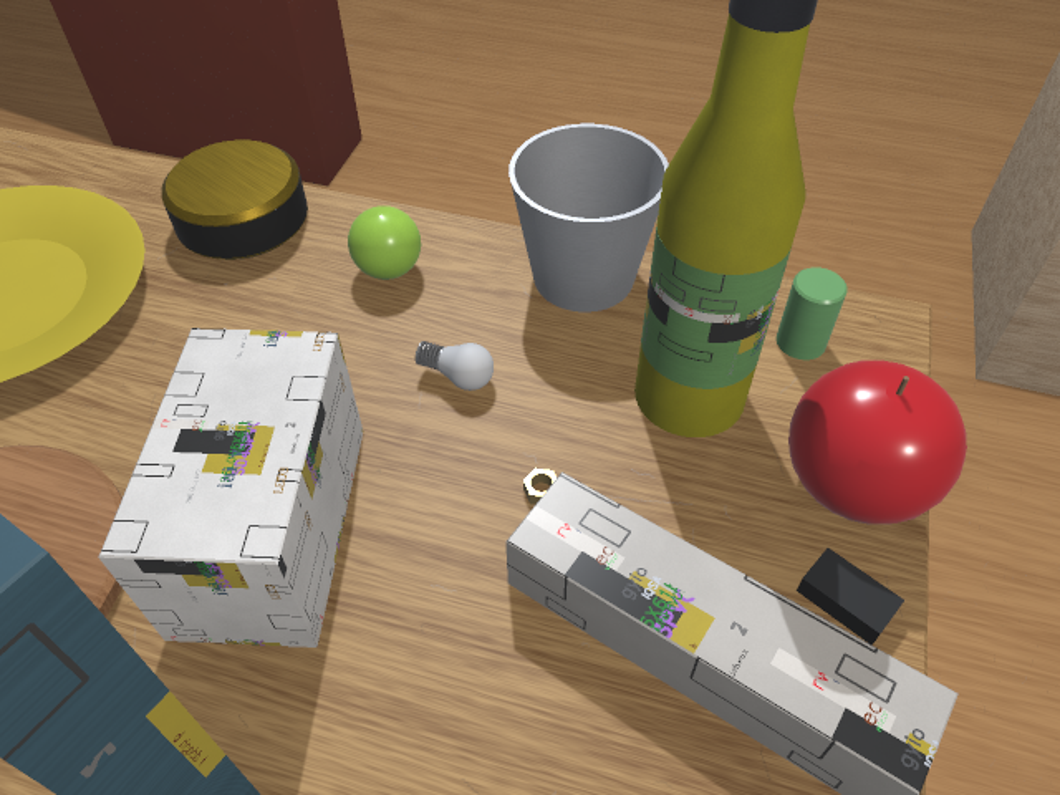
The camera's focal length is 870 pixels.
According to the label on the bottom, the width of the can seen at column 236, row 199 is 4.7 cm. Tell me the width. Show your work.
Actual size ≈ 4.7 cm, as given
There's nothing to calculate: the width is 4.7 cm.
